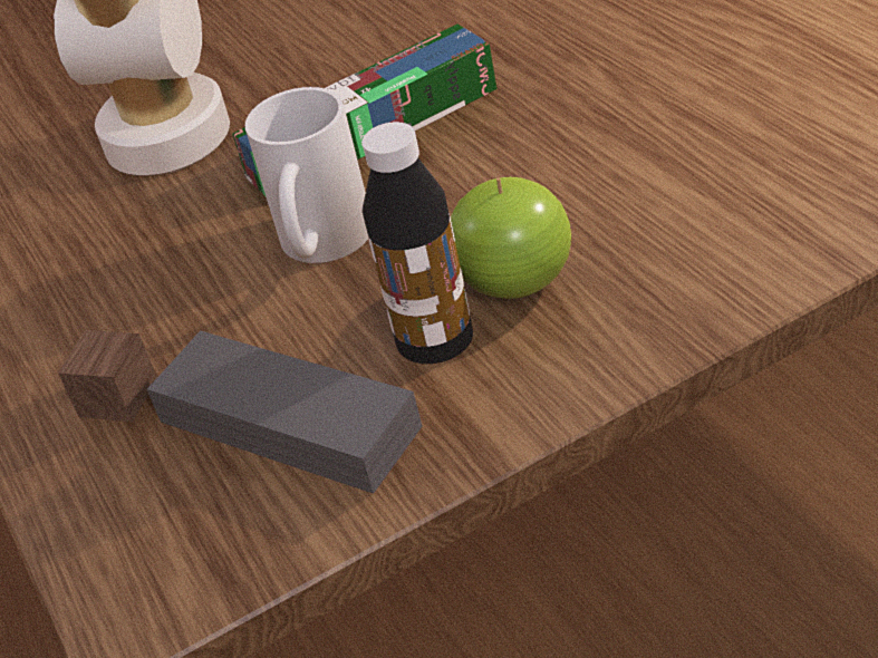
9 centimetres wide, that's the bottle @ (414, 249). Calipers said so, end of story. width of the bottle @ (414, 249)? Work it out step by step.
True size ≈ 9.0 cm, as given
No estimate is needed, so the answer is 9.0 cm.
